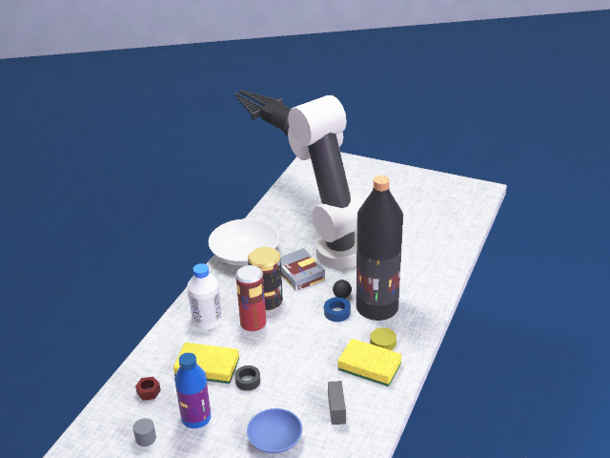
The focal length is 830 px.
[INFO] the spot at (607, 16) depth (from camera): 4.76 metres.
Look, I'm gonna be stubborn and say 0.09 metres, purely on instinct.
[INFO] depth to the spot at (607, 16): 4.76 metres.
